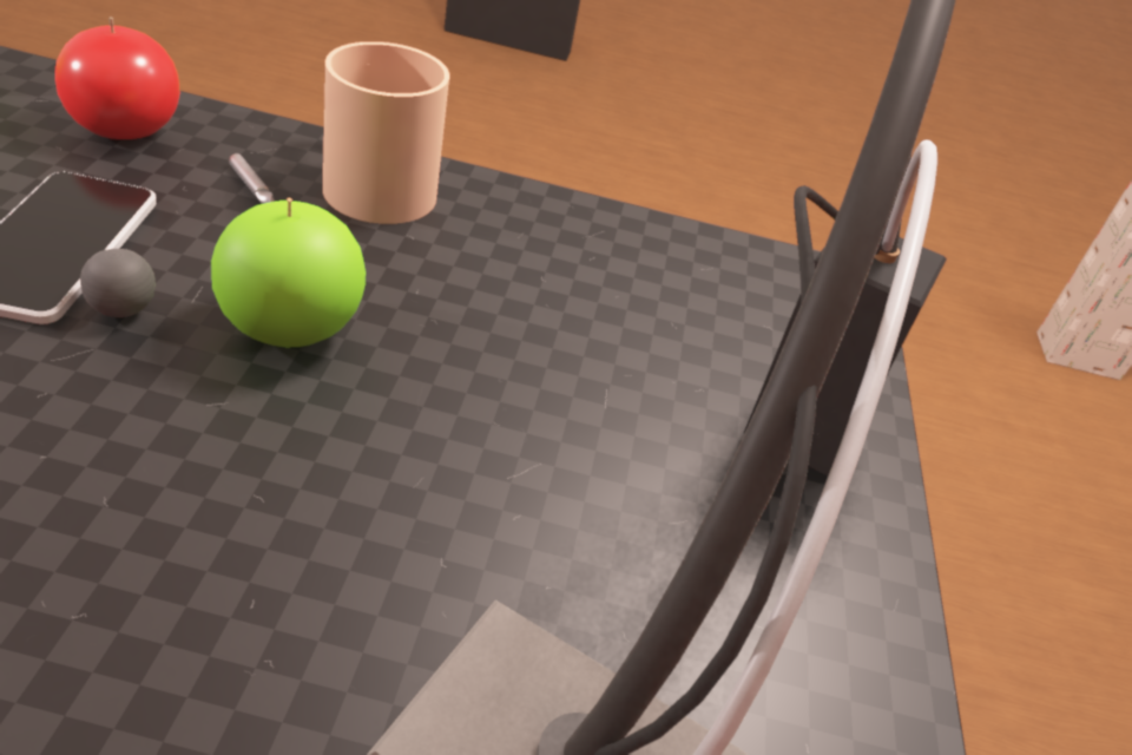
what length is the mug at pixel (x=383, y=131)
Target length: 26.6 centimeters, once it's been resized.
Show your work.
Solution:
Depth ~ 67.0 cm
Opposite edges: (382, 222), (388, 44)
Apparent size = sqrt((388 - 382)**2 + (222 - 44)**2) = 178 px
Focal length ~ 980 px
Real size = depth * apparent size / focal length = 67.0 * 178 / 980 = 12.2 cm
